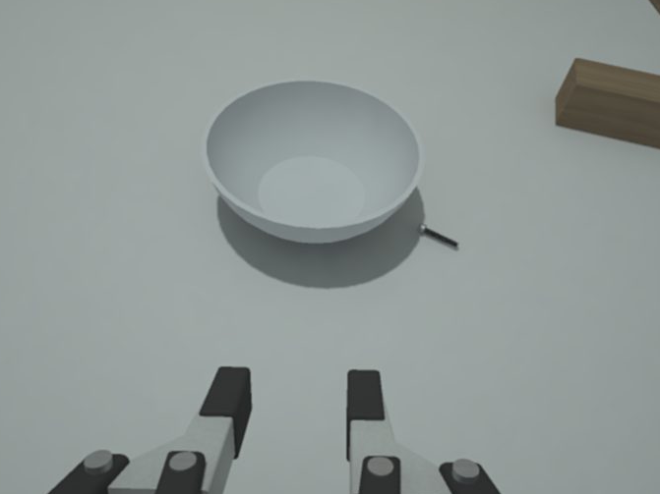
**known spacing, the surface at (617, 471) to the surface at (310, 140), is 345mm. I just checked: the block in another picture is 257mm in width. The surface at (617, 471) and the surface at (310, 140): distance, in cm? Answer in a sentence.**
The vector from the surface at (617, 471) to the surface at (310, 140) has a length of 34.5 cm.

